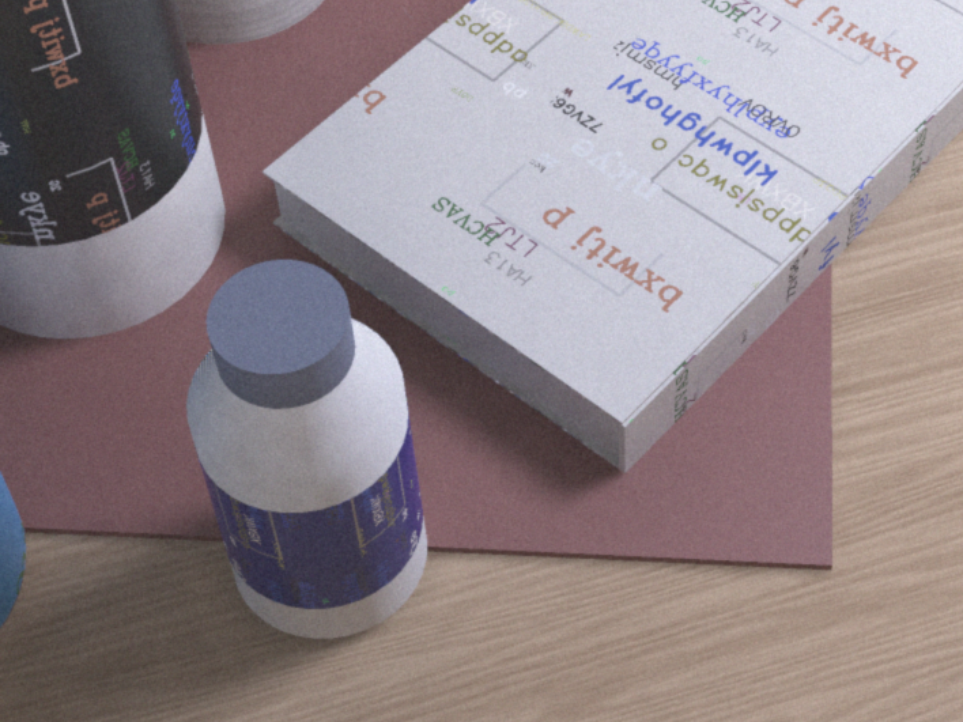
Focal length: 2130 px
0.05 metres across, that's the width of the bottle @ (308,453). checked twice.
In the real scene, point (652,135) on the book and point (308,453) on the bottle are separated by 0.18 metres, point to point.
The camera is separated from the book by 0.63 metres.
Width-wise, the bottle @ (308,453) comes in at 0.05 metres.
